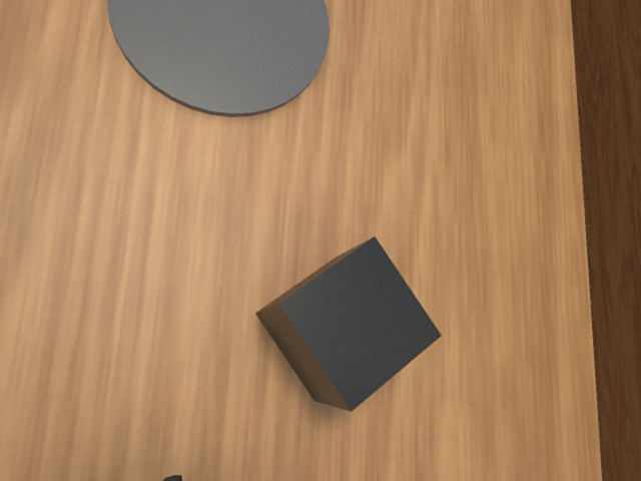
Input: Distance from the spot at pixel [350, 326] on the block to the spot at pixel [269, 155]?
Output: ~94 mm
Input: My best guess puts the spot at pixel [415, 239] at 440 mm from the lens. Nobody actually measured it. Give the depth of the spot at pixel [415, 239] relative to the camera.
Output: ~258 mm
